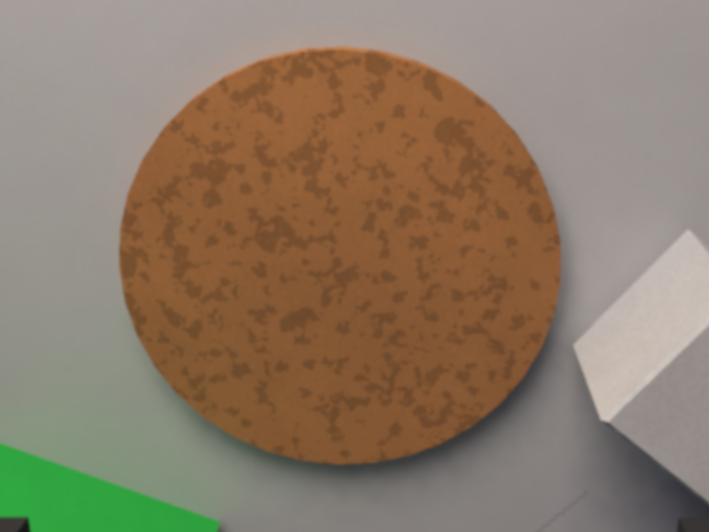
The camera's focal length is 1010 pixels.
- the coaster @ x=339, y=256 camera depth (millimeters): 196
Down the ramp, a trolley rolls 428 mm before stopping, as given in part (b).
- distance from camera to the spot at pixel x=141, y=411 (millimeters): 214
